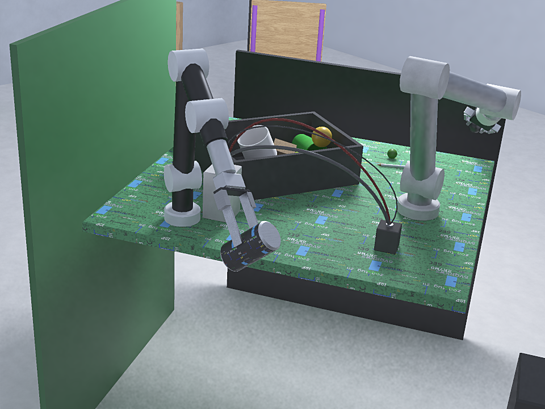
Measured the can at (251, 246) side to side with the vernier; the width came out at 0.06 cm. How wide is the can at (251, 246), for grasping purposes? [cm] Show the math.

0.06 cm can't be right, so I'll go by the picture.
Depth ≈ 168.4 cm
Edge pixels: (242, 232), (257, 259)
Size in pixels = √((257 - 242)² + (259 - 232)²) = 31 px
Focal length ≈ 810 px
True size = depth · size in pixels / focal length = 168.4 · 31 / 810 = 6.4 cm
